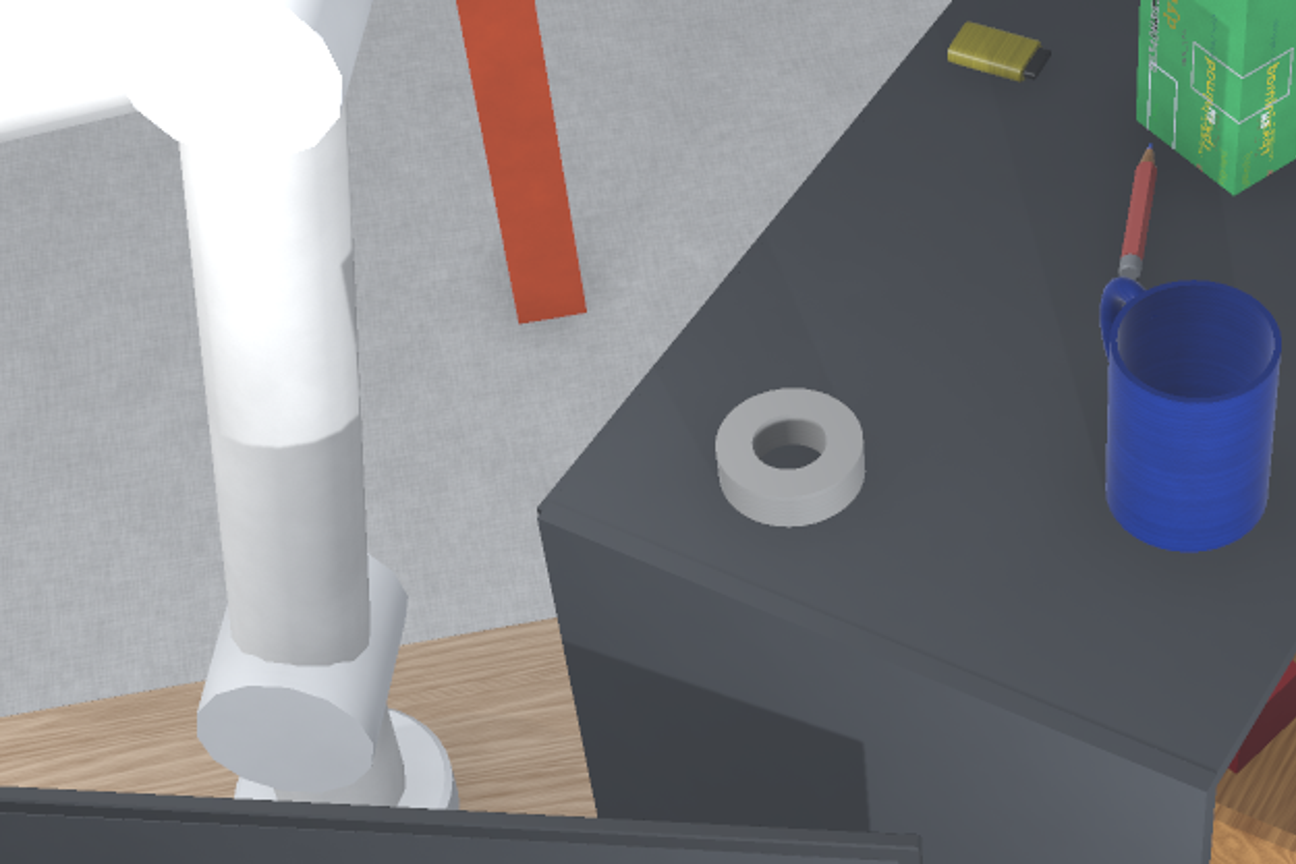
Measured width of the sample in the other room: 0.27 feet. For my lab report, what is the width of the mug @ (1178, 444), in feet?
0.2 feet
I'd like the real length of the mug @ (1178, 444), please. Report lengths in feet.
0.4 feet
